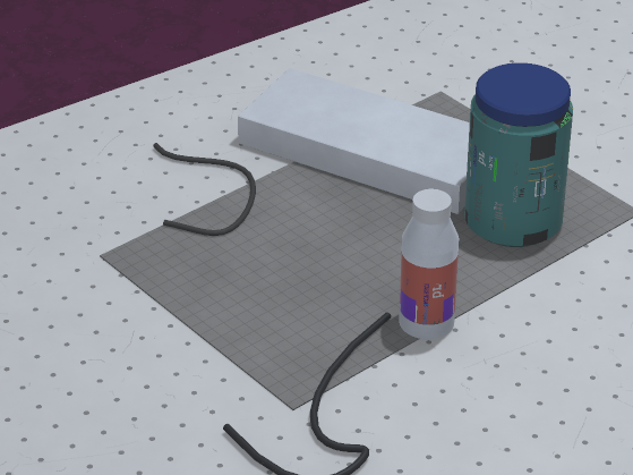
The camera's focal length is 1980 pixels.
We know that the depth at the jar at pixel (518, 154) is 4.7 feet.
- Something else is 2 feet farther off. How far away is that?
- 6.7 feet.
